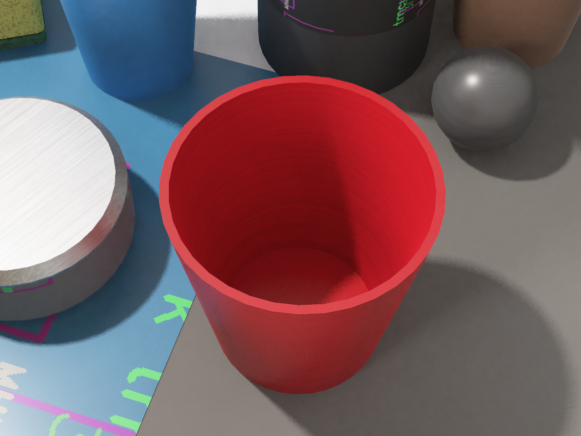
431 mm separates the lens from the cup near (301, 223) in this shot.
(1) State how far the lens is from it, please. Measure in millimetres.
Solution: 431 millimetres
